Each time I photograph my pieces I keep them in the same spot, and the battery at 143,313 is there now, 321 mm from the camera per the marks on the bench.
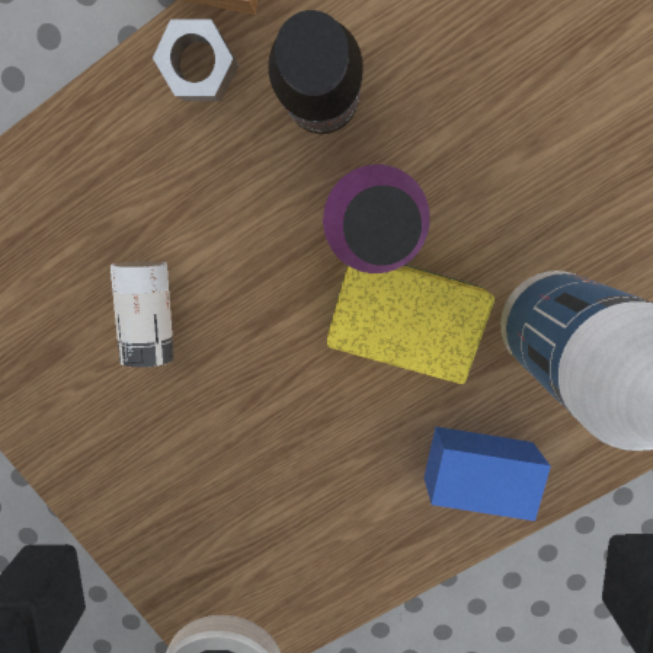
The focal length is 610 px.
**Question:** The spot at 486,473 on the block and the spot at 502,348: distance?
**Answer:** Straight line: 72 mm.

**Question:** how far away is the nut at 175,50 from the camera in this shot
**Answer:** That's 308 mm.

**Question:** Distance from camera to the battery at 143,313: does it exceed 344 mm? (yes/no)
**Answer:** No.

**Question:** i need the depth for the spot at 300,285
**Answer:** 344 mm from the camera.

